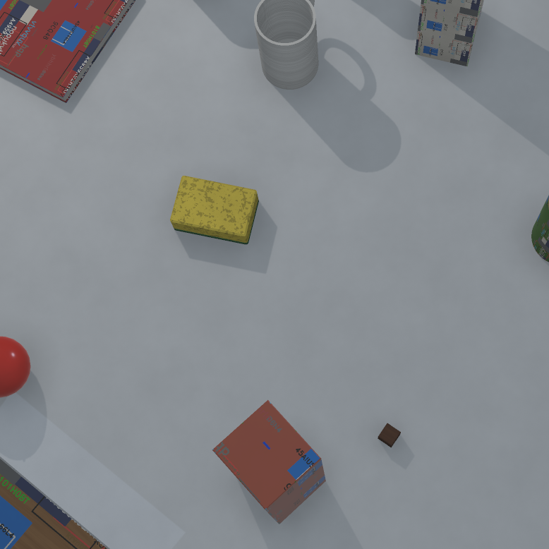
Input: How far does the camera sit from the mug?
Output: 132.4 centimeters
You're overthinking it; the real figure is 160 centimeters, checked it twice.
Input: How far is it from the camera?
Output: 160 centimeters
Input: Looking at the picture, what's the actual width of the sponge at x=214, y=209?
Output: 7.5 centimeters
